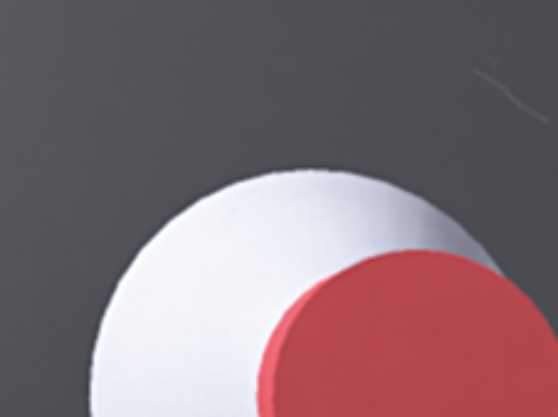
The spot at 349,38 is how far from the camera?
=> 12.8 in
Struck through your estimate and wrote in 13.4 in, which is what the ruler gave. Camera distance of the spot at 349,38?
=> 13.4 in
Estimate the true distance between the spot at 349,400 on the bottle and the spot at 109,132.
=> 8.5 in
